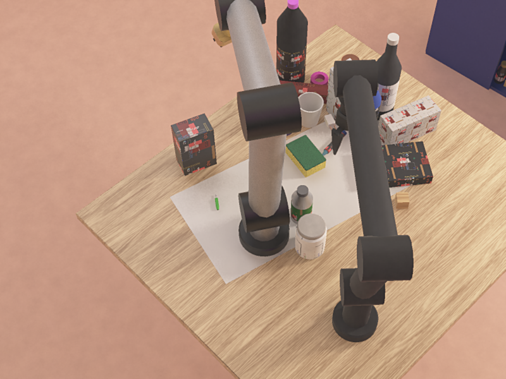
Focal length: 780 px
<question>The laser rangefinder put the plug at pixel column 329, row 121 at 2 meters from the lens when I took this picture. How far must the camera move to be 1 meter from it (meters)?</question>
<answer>1</answer>
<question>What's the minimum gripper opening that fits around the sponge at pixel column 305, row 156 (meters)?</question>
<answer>0.07</answer>
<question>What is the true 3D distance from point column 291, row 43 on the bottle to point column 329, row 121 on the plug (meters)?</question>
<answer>0.22</answer>
